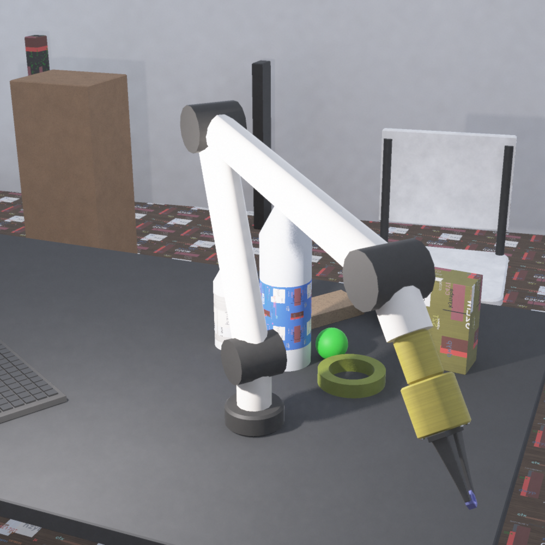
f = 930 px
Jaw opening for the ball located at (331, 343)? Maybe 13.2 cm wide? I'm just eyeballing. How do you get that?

Depth ≈ 161.1 cm
Endpoints: (315, 346), (346, 338)
Span in pixels = √((346 - 315)² + (346 - 338)²) = 32 px
Physical span = depth · span in pixels / focal length = 161.1 · 32 / 930 = 5.5 cm
